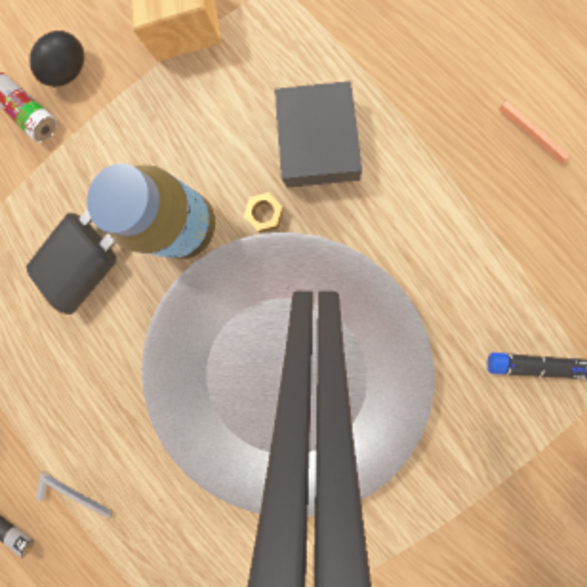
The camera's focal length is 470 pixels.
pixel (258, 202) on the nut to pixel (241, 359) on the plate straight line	3.5 in
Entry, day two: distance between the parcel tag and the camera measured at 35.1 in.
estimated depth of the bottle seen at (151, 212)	7.5 in
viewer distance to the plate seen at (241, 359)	10.4 in
